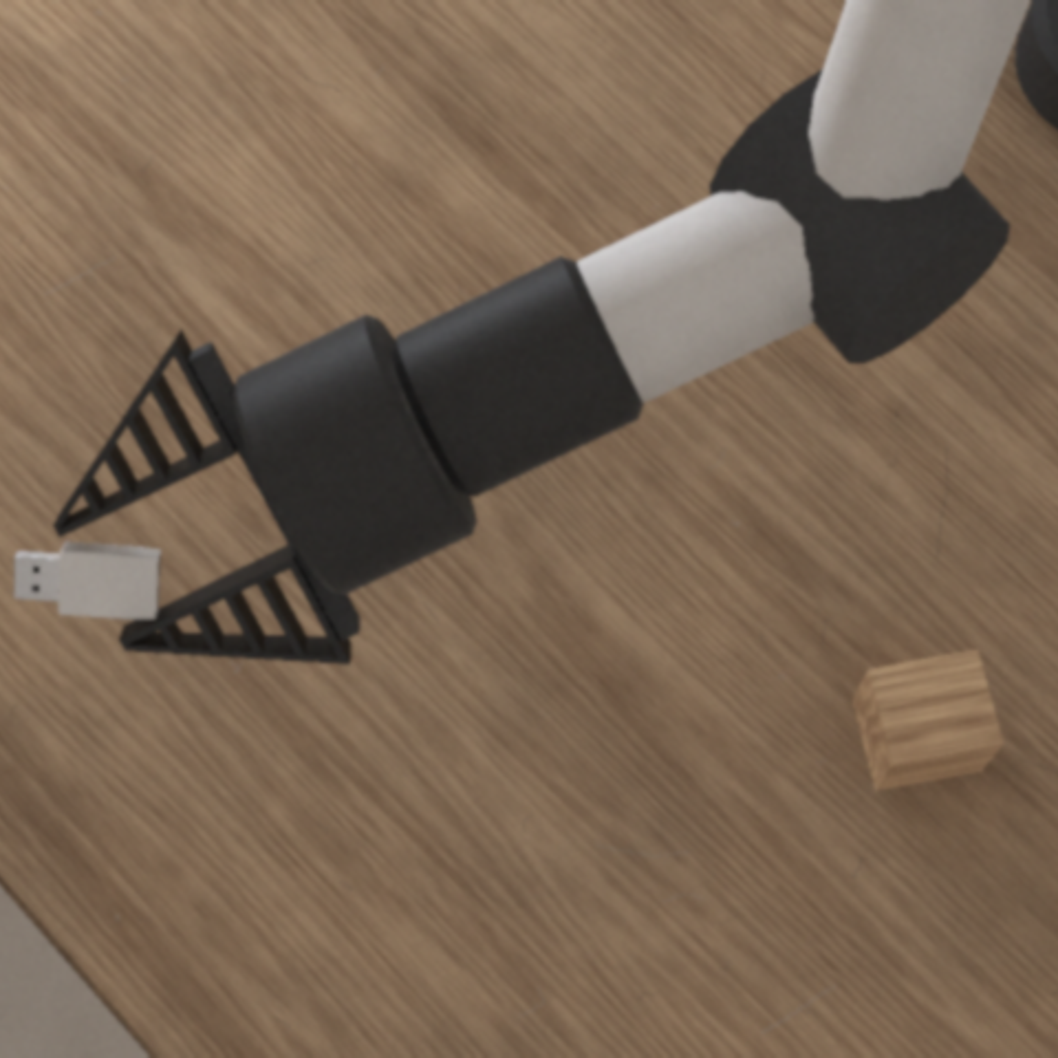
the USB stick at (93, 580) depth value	59cm
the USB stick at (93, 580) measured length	4cm
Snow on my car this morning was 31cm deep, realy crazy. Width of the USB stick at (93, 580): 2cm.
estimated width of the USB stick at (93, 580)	2cm
